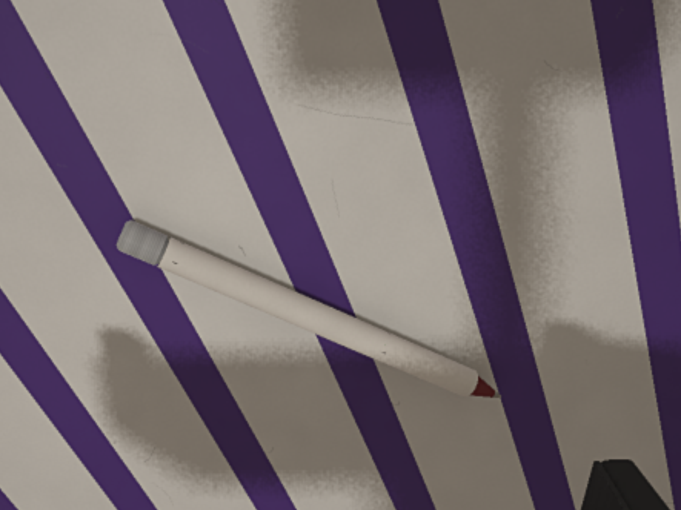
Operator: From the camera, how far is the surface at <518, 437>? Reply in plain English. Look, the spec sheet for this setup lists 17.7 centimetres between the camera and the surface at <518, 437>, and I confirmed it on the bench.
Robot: The depth of the surface at <518, 437> is 17.7 centimetres.
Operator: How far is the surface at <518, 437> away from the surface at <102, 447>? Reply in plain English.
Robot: Going straight from the surface at <518, 437> to the surface at <102, 447> covers 10.7 centimetres.
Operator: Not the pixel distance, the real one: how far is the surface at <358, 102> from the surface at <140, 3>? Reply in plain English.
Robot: The Euclidean distance from the surface at <358, 102> to the surface at <140, 3> measures 4.4 centimetres.
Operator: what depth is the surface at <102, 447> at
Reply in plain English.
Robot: The range from the camera to the surface at <102, 447> is 16.8 centimetres.
